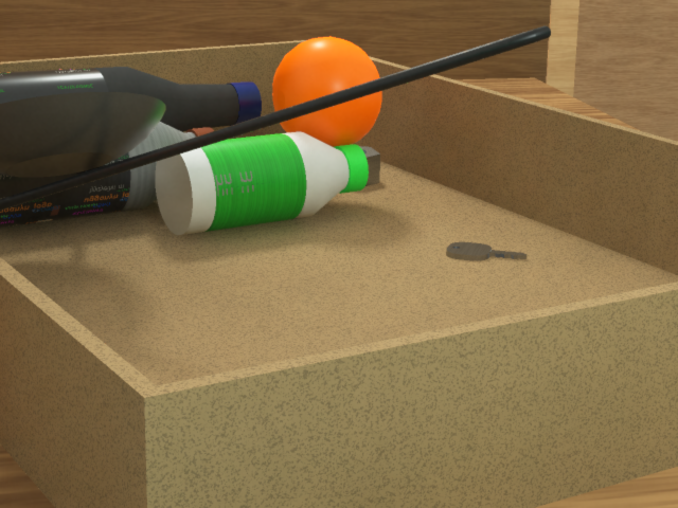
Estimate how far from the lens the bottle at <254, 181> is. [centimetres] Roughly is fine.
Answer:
Approx. 83 centimeters
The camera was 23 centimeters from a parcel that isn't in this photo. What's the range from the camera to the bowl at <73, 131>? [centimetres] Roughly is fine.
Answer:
Approx. 72 centimeters
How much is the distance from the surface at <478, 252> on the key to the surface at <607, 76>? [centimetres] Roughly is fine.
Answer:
Approx. 361 centimeters
